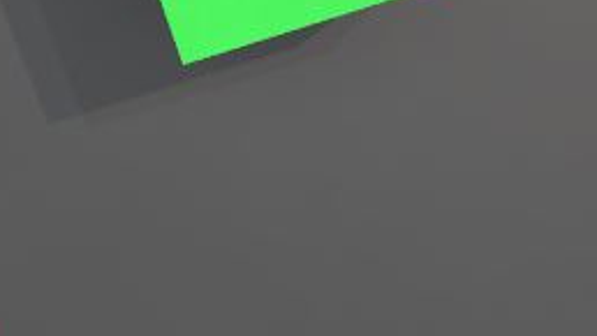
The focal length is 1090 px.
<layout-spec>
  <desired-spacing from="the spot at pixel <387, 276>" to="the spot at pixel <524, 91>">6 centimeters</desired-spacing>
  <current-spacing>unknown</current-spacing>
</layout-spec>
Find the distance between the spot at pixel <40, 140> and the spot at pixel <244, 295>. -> 8 centimeters
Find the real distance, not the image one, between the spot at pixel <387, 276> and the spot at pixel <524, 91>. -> 7 centimeters
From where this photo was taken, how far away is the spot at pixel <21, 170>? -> 32 centimeters
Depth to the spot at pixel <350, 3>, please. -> 27 centimeters
